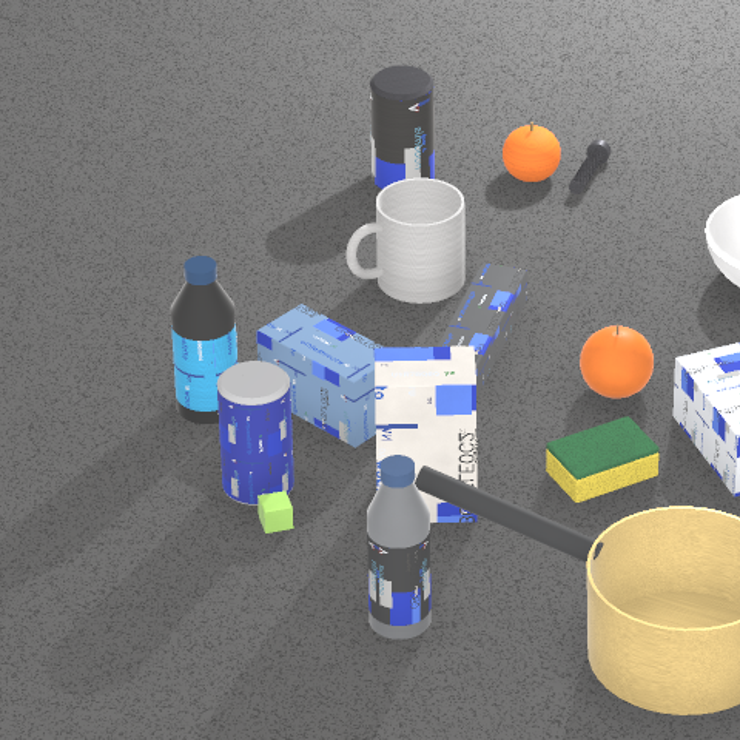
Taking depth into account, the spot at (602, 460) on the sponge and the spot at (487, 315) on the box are 0.25 m apart.
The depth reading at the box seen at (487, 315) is 3.38 m.
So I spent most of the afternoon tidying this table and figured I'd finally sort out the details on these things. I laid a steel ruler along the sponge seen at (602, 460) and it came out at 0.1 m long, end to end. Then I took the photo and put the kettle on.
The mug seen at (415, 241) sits 3.51 m from the camera.
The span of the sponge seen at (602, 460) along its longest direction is 0.1 m.
